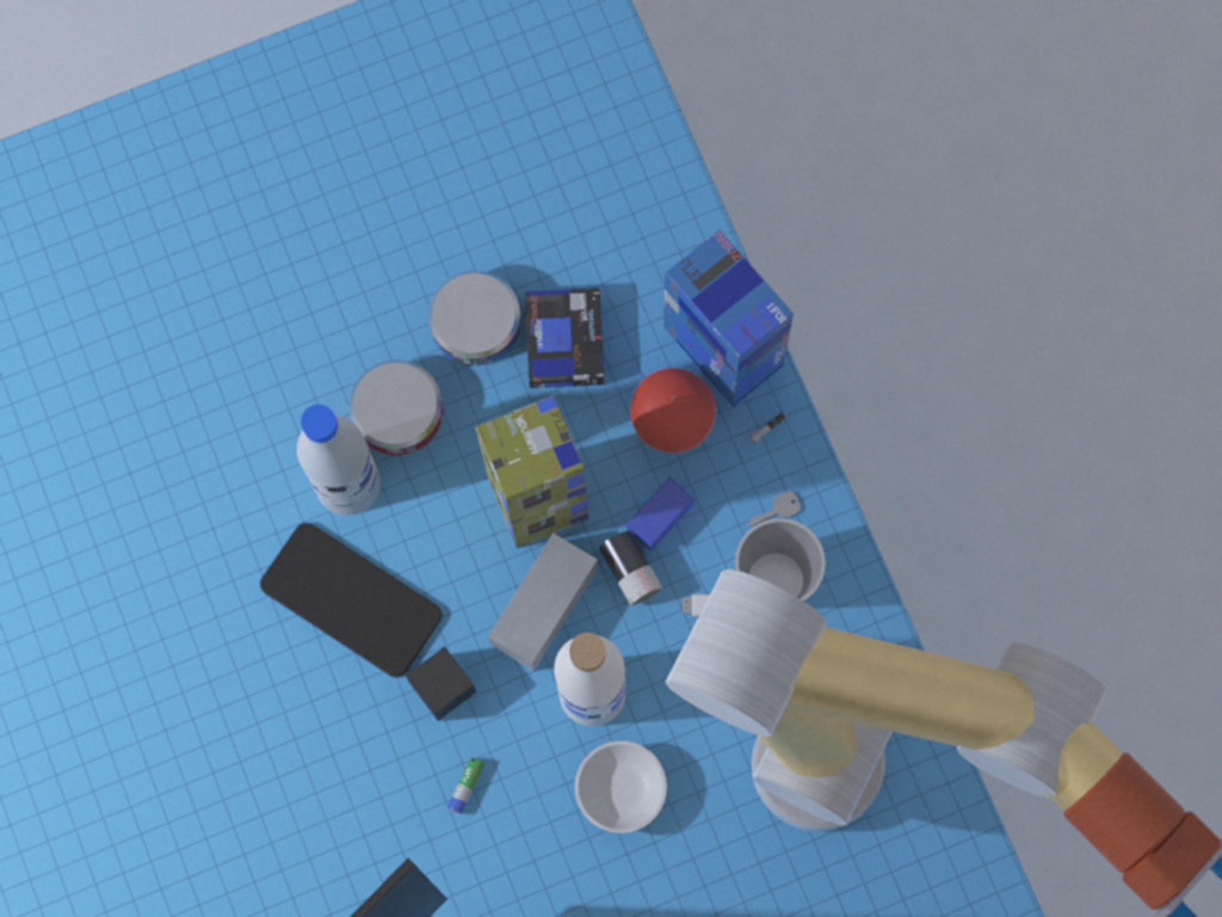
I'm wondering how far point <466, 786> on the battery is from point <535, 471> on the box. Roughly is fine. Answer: About 32 centimeters.
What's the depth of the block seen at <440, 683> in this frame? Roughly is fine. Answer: About 235 centimeters.
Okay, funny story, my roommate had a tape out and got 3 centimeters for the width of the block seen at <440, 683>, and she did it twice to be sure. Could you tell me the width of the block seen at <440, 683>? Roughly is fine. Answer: 3 centimeters.
